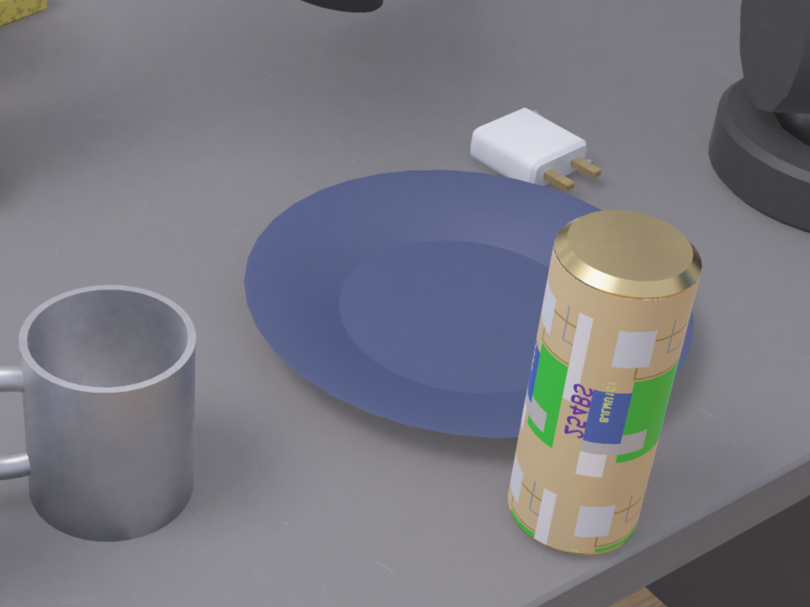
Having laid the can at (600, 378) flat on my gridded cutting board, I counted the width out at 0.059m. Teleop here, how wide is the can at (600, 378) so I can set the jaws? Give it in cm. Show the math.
Physical size = 5.9 cm (as stated)
So the width is 5.9 cm.
